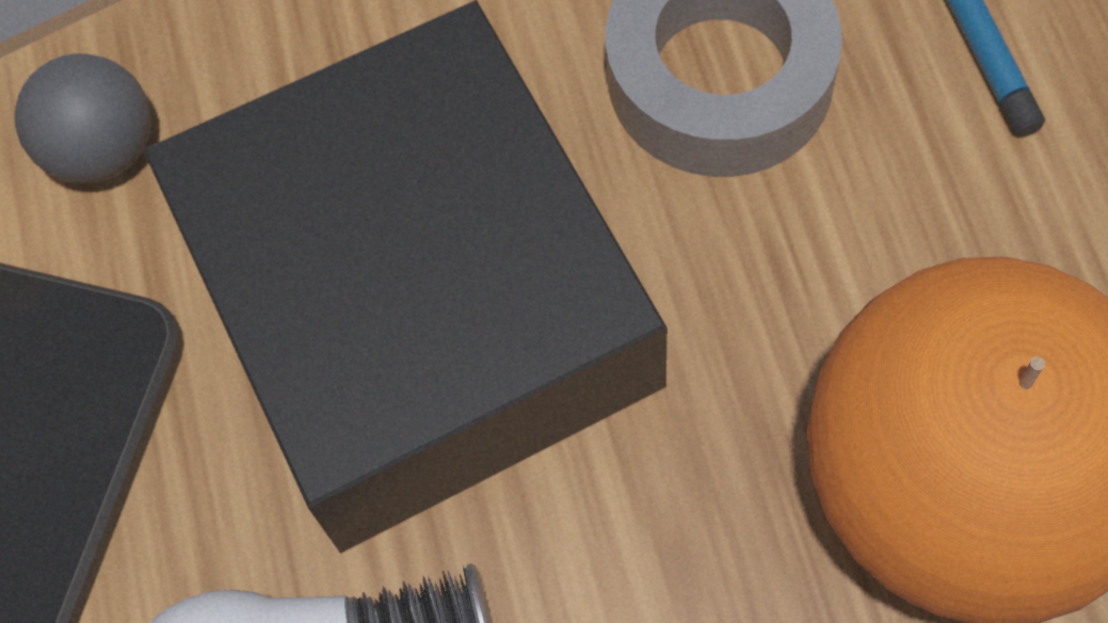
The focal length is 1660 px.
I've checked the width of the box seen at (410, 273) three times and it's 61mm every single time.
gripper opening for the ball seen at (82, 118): 22mm.
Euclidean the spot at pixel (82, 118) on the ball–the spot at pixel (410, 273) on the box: 68mm.
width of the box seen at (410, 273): 61mm.
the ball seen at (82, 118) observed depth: 285mm.
